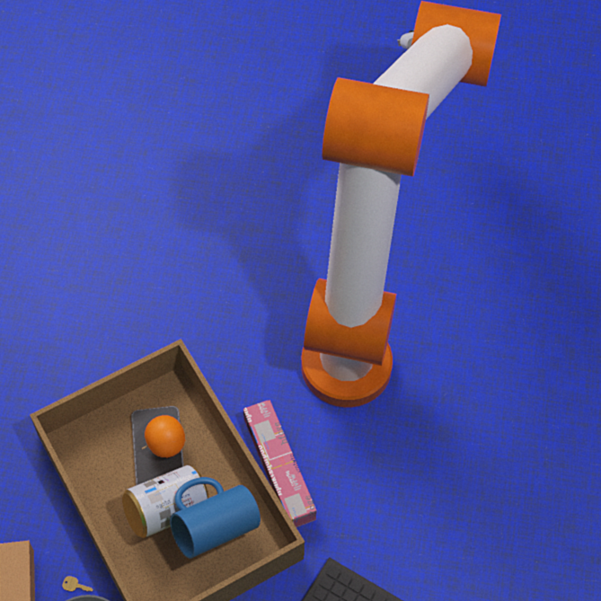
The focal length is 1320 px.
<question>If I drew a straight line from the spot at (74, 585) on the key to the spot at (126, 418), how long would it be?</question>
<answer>0.27 m</answer>
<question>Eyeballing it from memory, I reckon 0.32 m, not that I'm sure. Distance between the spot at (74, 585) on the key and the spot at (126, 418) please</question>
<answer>0.27 m</answer>
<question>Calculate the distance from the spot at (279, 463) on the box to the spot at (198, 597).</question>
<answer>0.25 m</answer>
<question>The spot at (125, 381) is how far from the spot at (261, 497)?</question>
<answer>0.28 m</answer>
